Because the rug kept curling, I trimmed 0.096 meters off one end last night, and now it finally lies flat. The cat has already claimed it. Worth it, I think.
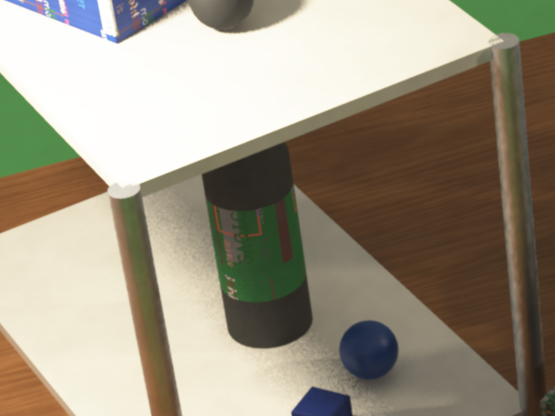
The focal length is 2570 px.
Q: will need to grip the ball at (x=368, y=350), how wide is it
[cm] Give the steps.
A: Depth ≈ 170.5 cm
Opposite edges: (339, 349), (397, 349)
Apparent size = 397 - 339 = 58 px
Physical size = depth * apparent size / focal length = 170.5 * 58 / 2570 = 3.8 cm
